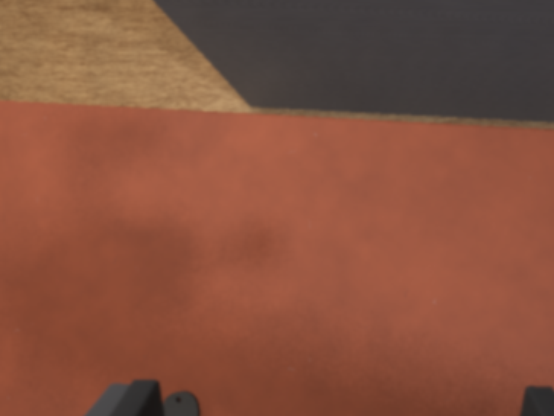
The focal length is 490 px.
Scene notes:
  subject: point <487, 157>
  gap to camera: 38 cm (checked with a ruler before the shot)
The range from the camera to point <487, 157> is 38 cm.
